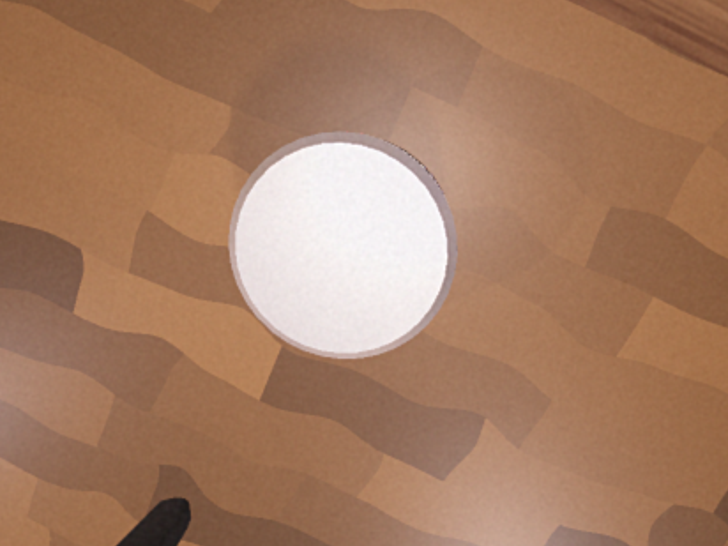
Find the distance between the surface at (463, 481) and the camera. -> 242 mm.
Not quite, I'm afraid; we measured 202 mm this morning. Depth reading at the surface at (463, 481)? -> 202 mm.
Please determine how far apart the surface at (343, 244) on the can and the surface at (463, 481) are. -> 112 mm.
